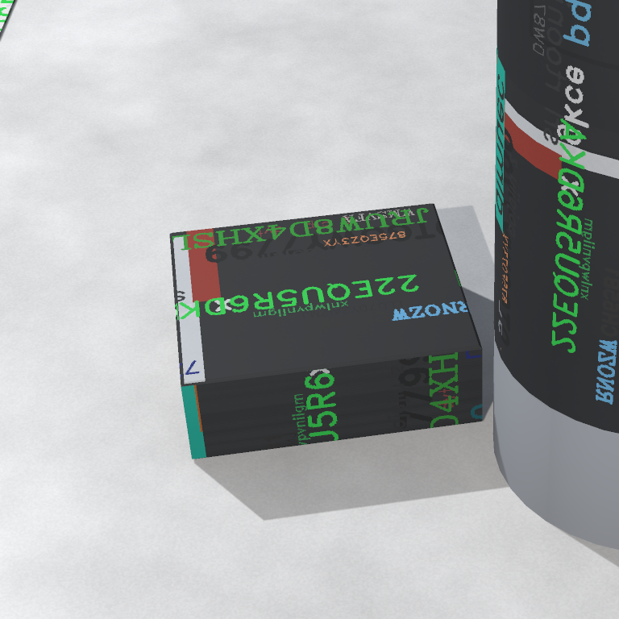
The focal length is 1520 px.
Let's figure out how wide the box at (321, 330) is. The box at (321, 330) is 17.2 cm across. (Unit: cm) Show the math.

True size = 17.2 cm (given)
No estimate is needed, so the answer is 17.2 cm.
